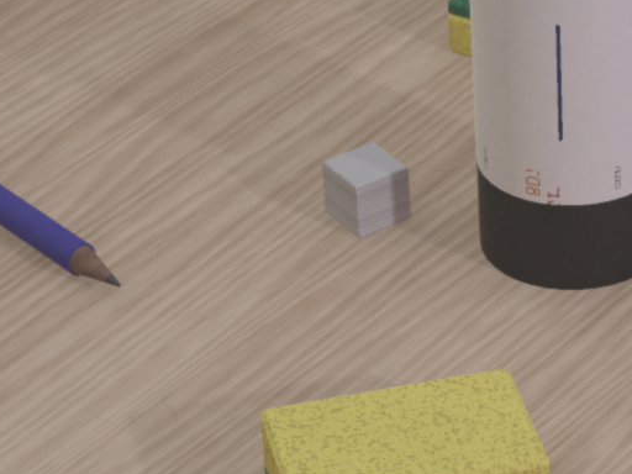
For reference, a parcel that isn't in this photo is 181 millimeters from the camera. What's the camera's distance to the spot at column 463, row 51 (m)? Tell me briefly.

It's 1.54 metres away.

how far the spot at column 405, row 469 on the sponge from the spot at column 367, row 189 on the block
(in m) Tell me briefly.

Around 0.2 metres.

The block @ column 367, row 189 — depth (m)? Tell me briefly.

Looks like 1.41 metres.

